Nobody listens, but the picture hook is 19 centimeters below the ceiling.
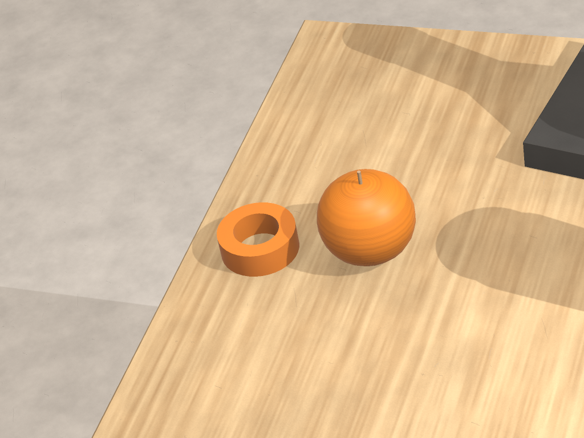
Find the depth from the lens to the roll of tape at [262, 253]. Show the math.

Physical size ≈ 5.4 cm
Opposite edges: (219, 247), (296, 231)
Size in the image = sqrt((296 - 219)^2 + (247 - 231)^2) = 79 px
Focal length ≈ 1700 px
Distance = focal length * physical size / size in the image = 1700 * 5.4 / 79 = 116.2 cm
